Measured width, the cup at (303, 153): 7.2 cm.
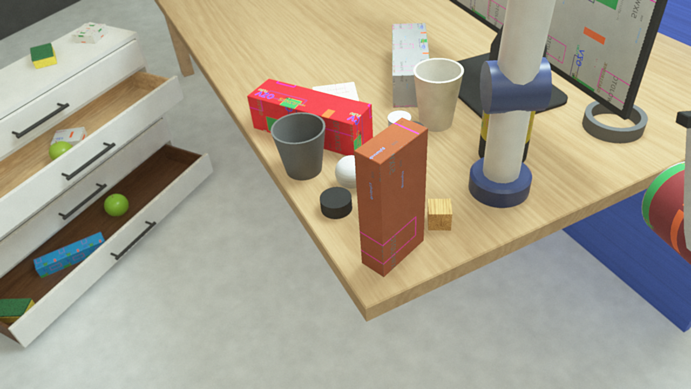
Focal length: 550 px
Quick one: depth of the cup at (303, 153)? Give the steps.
Actual span ≈ 7.2 cm, as given
Endpoints: (276, 146), (323, 146)
Span in pixels = 323 − 276 = 47 px
Depth = focal length × actual span / span in pixels = 550 × 7.2 / 47 = 84.3 cm
